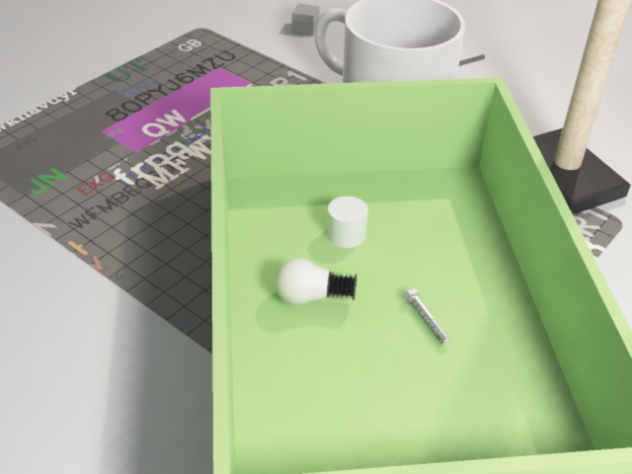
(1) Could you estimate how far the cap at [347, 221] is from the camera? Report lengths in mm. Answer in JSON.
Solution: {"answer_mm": 514}
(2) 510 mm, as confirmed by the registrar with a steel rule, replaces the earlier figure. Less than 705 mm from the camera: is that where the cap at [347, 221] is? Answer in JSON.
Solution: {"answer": true}
